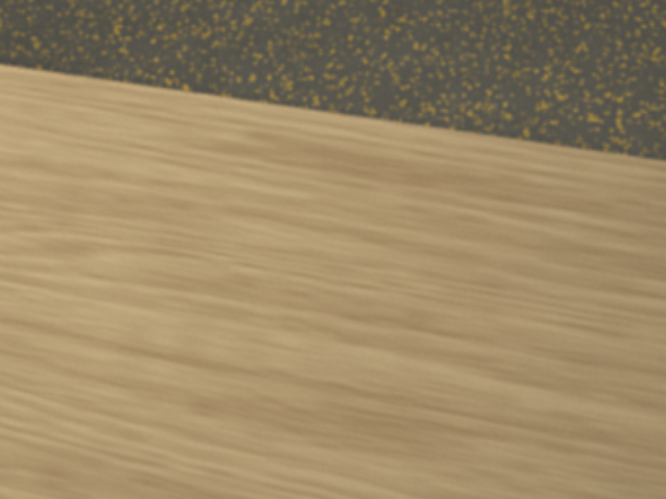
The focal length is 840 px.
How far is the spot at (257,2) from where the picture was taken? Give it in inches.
60

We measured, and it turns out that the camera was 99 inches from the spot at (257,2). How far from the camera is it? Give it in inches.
99

